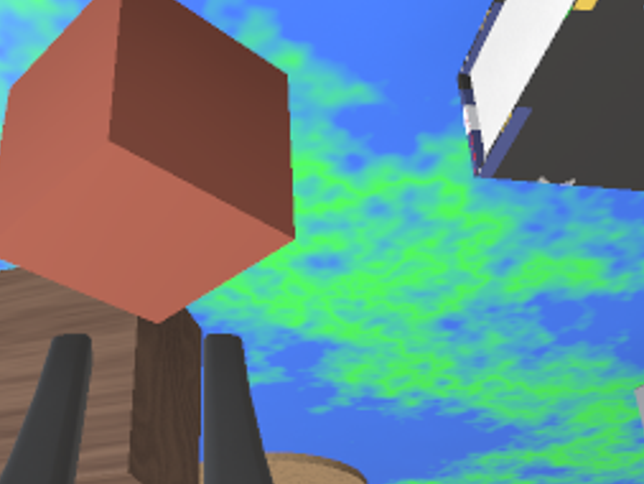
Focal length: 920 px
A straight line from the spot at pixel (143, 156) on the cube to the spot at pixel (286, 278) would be 4.8 inches long.
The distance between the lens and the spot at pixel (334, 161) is 9.1 inches.
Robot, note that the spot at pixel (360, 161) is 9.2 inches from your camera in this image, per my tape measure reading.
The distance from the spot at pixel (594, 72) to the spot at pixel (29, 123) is 4.3 inches.
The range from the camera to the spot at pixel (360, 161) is 9.2 inches.
